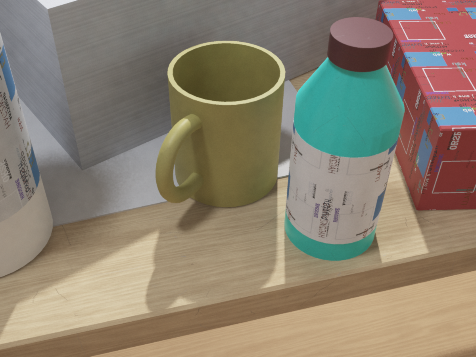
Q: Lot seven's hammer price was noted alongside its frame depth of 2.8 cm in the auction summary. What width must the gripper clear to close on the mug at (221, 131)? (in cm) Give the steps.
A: Distance ~ 37.0 cm
Edges: (171, 119), (280, 128)
Apparent size = sqrt((280 - 171)**2 + (128 - 119)**2) = 109 px
Focal length ~ 600 px
True size = distance * apparent size / focal length = 37.0 * 109 / 600 = 6.7 cm
